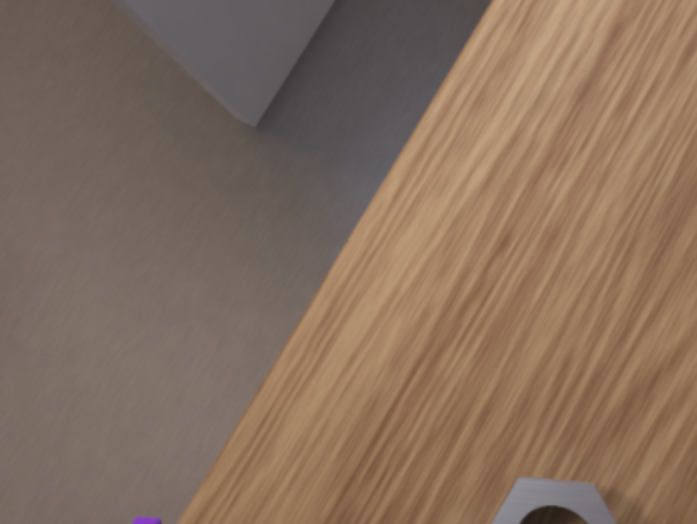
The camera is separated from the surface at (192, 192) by 146 centimeters.
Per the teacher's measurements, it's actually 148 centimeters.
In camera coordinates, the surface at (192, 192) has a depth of 148 centimeters.
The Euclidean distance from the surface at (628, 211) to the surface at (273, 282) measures 114 centimeters.
